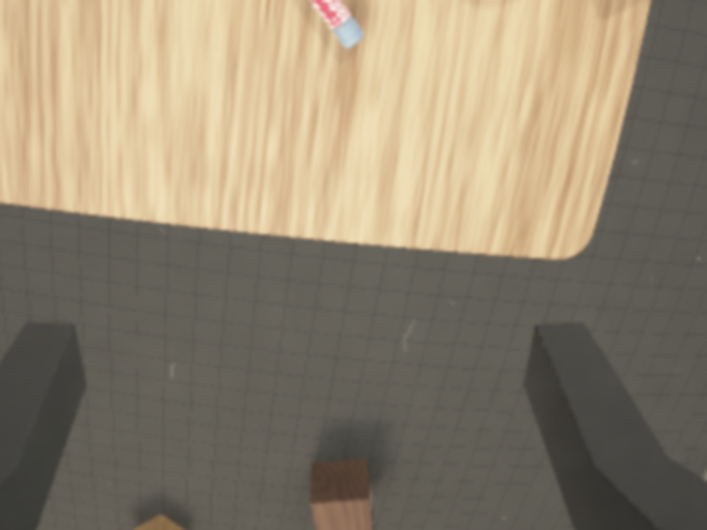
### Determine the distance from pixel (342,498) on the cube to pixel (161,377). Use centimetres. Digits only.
12

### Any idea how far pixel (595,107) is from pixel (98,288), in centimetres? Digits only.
26

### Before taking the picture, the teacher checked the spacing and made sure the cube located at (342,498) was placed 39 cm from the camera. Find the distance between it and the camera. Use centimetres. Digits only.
39

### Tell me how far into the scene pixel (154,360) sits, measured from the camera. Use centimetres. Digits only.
37

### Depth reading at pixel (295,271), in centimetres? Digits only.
35

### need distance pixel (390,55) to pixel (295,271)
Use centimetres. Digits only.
11

